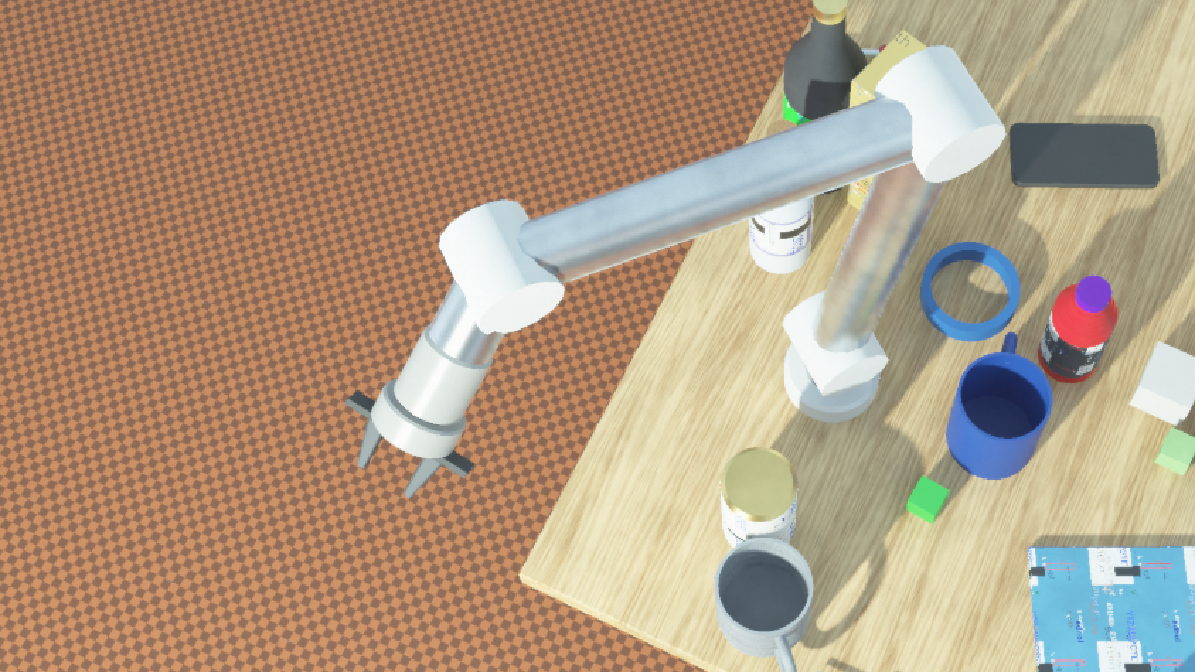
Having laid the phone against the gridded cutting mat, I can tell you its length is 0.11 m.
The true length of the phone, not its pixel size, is 0.11 m.
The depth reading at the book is 1.21 m.
